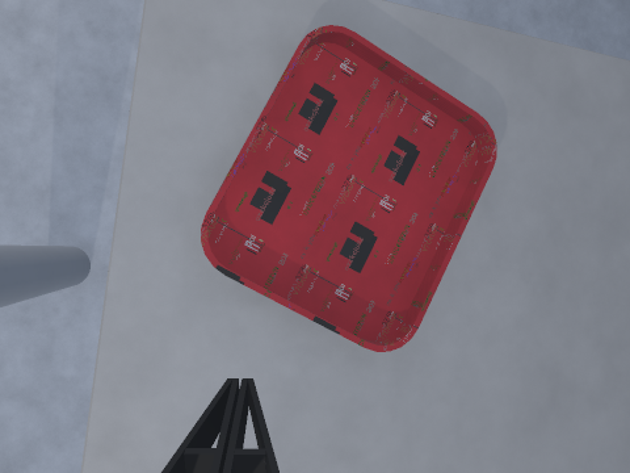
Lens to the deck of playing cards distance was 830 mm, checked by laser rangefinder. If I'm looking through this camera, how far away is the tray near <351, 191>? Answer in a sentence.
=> The camera sees the tray near <351, 191> at a depth of 380 mm.
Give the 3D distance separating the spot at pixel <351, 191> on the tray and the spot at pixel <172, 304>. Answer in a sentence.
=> From the spot at pixel <351, 191> on the tray to the spot at pixel <172, 304> it is 185 mm.
